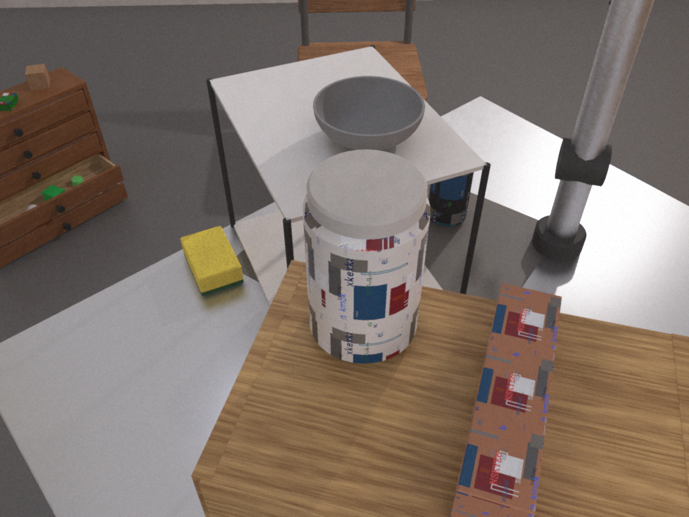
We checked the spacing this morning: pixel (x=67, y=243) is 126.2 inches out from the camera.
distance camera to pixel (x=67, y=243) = 126.2 inches
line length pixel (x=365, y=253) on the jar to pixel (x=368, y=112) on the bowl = 22.5 inches
